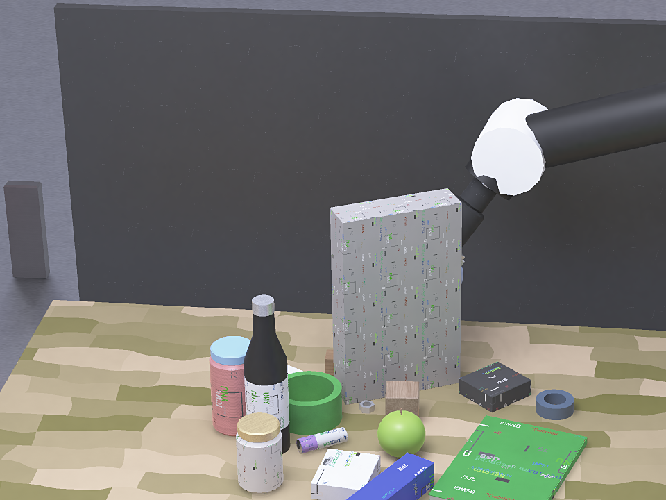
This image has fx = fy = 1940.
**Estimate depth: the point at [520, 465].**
264 cm.

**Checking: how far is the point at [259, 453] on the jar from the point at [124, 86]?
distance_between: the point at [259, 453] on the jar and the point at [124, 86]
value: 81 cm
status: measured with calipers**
81 cm.

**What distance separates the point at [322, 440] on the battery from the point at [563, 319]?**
67 cm.

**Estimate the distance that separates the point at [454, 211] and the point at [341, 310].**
21 cm.

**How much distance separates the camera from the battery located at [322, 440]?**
269 cm.

